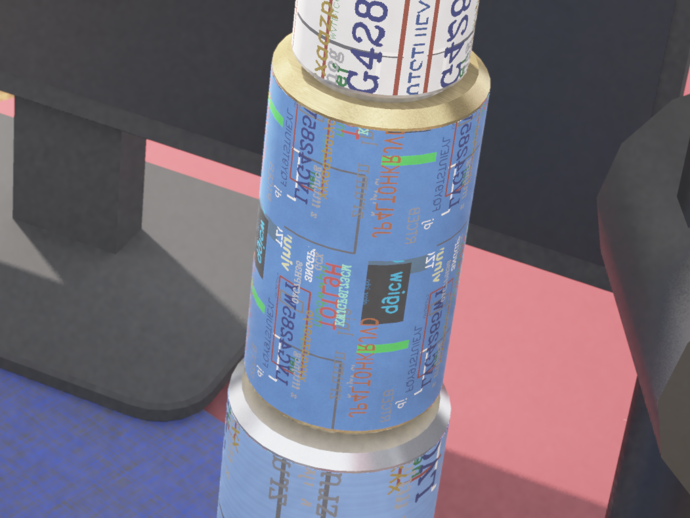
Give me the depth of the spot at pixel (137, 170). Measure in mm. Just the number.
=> 982
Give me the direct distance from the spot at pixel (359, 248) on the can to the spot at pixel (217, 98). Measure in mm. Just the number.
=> 280
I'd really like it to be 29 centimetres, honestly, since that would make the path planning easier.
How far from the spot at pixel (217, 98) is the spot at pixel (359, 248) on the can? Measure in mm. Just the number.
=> 280
